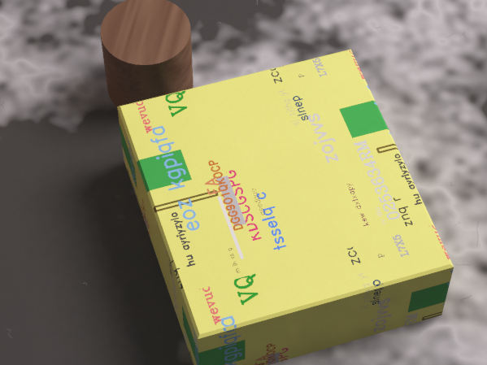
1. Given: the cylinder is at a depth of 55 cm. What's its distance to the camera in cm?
55
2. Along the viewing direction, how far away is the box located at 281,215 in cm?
50.6
